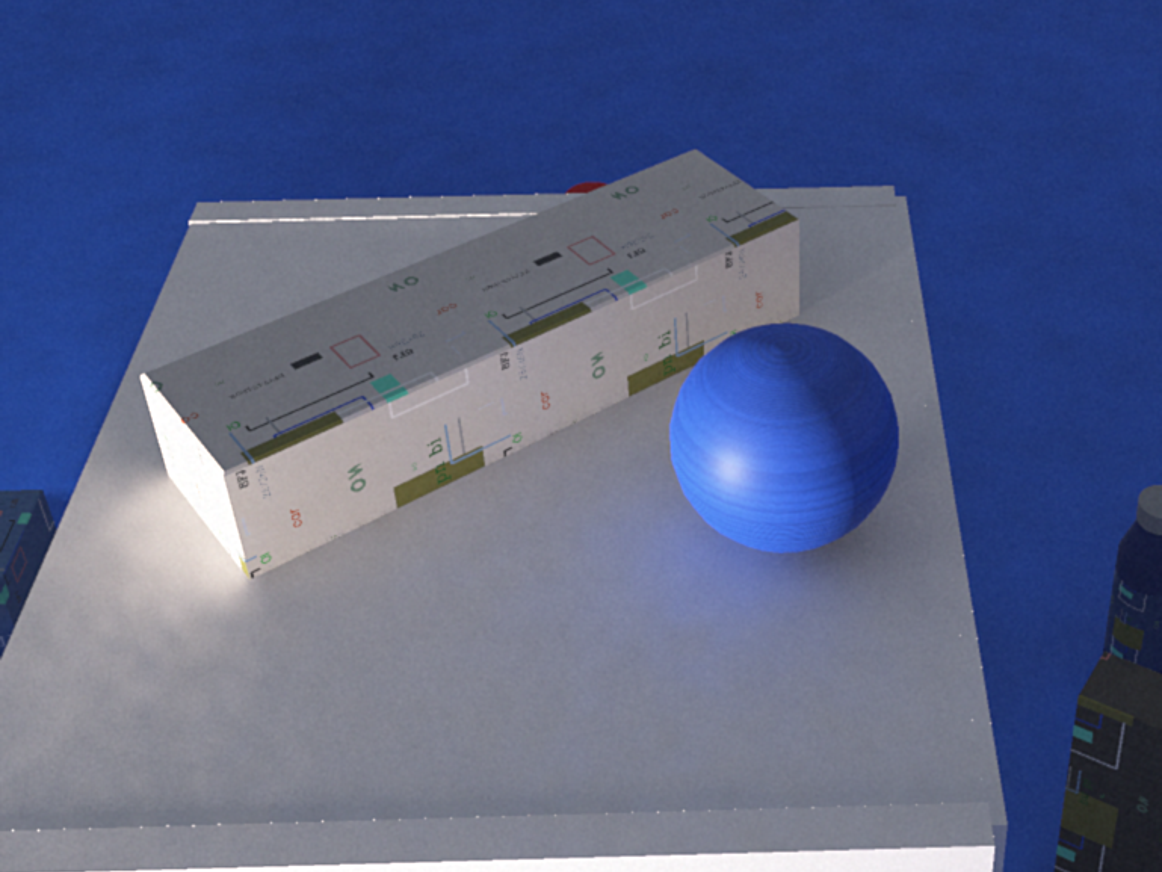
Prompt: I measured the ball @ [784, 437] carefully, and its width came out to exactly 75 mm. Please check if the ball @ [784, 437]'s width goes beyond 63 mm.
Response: yes

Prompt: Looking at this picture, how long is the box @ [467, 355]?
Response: 248 mm

